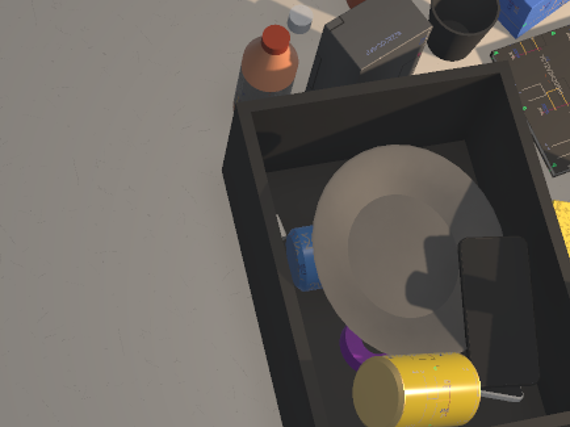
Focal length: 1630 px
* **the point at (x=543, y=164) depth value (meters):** 1.9
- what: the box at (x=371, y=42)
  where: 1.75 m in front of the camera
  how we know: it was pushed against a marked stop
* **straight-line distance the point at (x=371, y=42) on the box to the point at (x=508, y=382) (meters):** 0.39
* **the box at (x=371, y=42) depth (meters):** 1.75
